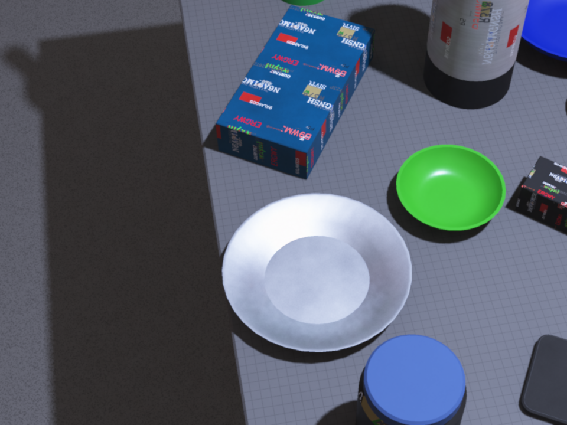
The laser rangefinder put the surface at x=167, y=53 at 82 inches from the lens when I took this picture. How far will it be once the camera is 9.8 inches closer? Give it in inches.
72.2 inches
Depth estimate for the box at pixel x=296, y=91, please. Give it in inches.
~38.7 inches
